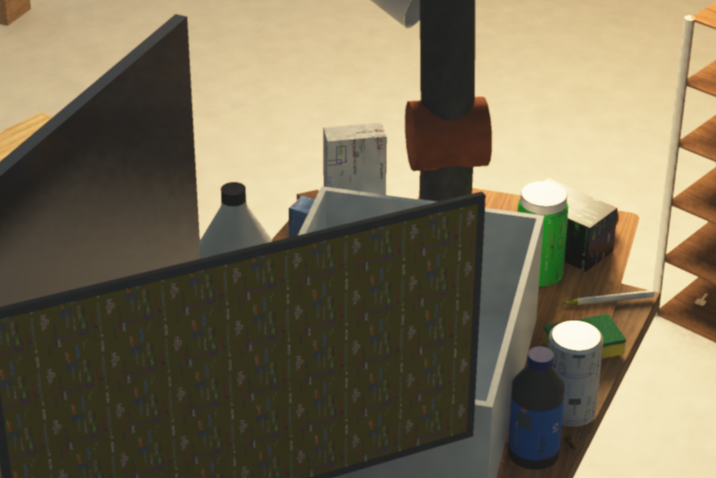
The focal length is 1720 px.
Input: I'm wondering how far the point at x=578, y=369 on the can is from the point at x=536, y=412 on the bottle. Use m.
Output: 0.09 meters
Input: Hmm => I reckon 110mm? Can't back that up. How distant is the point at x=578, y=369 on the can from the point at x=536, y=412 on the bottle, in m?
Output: 0.09 meters
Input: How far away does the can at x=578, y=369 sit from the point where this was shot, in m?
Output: 2.1 meters
